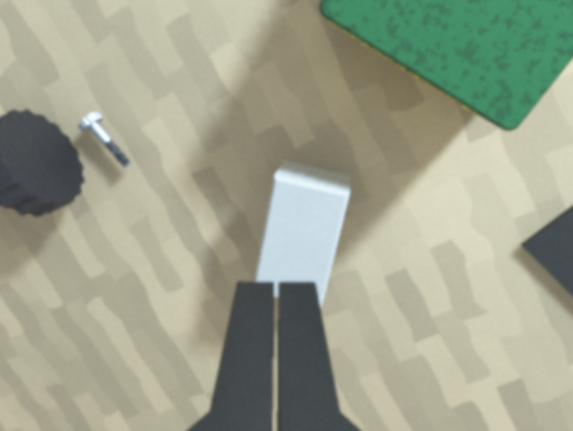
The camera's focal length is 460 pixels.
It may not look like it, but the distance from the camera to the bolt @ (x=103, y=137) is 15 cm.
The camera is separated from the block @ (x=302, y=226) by 13.4 cm.
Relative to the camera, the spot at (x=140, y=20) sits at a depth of 14.1 cm.
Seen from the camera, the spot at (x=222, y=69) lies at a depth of 14.2 cm.
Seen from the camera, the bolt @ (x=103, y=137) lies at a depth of 15 cm.
